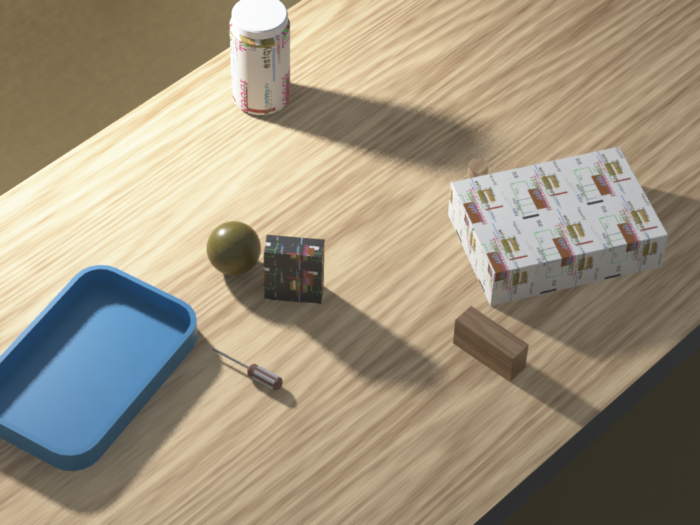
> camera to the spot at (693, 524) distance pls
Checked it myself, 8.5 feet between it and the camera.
8.5 feet
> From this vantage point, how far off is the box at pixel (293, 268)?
7.6 feet
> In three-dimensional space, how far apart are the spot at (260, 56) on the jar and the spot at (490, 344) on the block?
1.6 feet
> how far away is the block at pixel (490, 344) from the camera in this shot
7.5 feet
